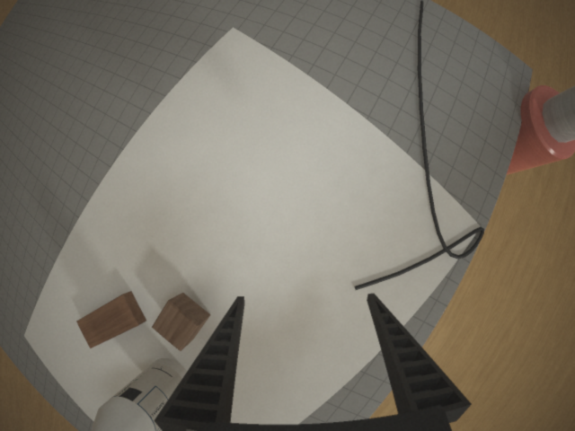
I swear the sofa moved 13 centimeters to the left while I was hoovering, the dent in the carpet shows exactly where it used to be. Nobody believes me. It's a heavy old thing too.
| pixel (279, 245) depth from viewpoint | 26 centimeters. |
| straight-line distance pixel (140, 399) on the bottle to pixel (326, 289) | 19 centimeters. |
